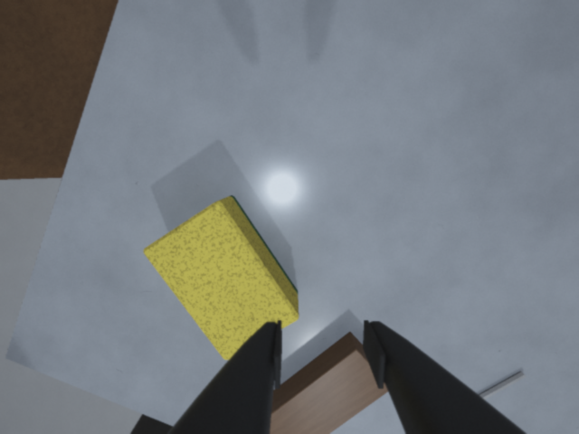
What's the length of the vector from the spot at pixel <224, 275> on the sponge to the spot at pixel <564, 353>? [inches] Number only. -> 11.4
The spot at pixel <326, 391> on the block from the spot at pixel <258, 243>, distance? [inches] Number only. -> 5.1
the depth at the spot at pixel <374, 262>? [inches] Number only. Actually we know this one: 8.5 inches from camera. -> 8.5
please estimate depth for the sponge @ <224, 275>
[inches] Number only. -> 6.9
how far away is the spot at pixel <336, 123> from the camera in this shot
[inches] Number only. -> 7.8
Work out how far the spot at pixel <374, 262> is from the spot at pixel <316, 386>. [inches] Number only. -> 4.2
